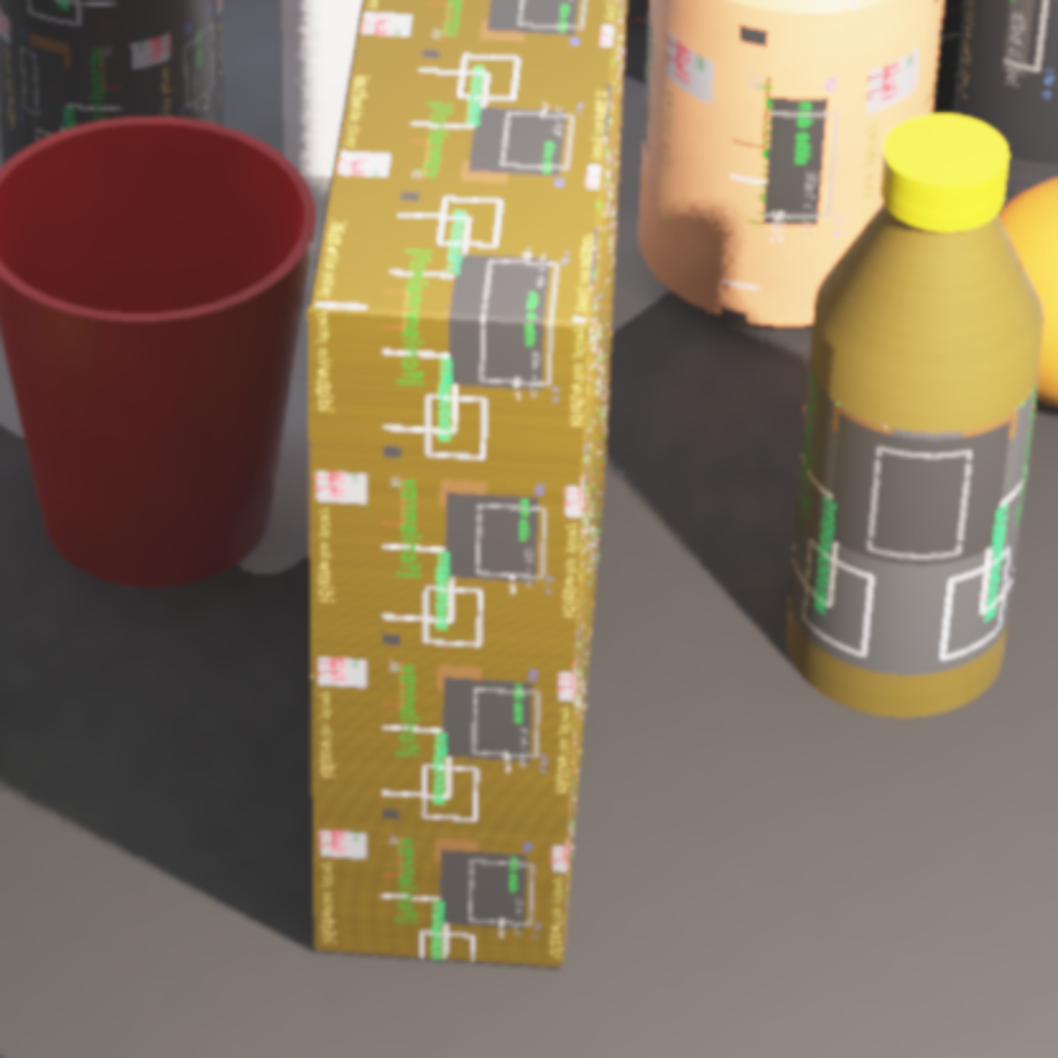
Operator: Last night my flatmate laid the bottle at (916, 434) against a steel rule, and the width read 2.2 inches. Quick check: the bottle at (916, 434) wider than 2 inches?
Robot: Yes.
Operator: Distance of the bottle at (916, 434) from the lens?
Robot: 43.9 inches.
